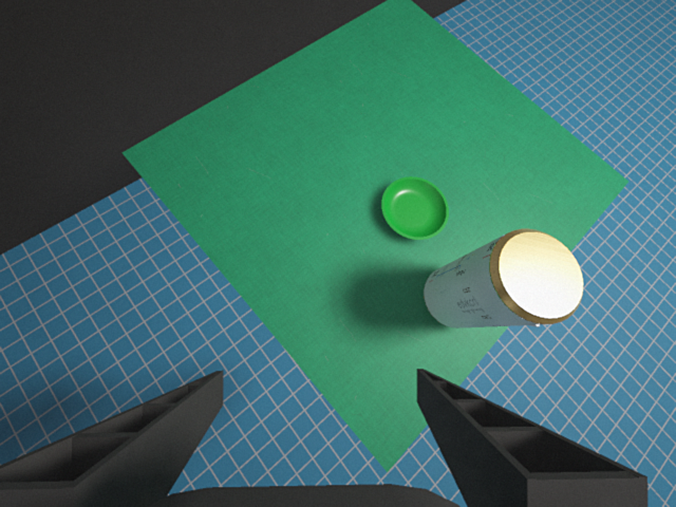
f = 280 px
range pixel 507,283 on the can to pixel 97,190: 80 cm
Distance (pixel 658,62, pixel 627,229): 32.5 cm
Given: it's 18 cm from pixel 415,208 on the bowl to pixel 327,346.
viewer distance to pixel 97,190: 61.1 cm
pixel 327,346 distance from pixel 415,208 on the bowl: 18 cm
